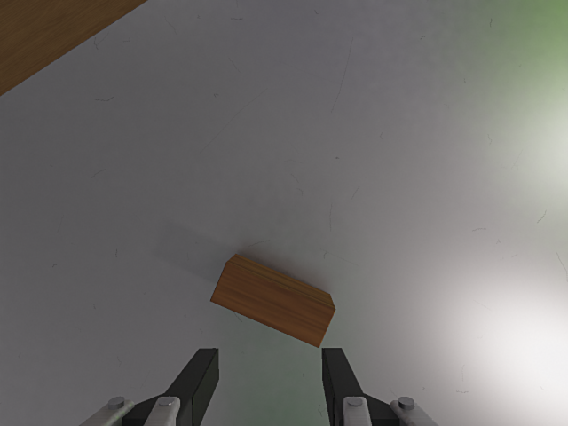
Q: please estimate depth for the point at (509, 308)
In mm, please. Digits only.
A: 303
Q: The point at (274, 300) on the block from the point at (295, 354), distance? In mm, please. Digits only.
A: 77
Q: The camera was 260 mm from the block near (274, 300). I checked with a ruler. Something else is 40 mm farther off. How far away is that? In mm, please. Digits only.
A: 300
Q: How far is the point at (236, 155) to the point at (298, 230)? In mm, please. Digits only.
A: 83
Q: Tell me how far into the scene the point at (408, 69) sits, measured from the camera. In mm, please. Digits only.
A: 295
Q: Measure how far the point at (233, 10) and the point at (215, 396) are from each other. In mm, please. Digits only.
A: 334
